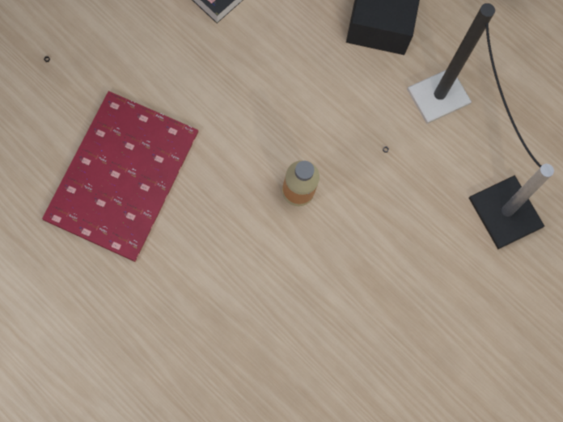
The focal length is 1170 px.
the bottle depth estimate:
1.9 m
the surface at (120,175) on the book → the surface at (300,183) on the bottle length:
0.3 m
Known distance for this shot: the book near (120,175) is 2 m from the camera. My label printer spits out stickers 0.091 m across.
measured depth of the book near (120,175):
2 m
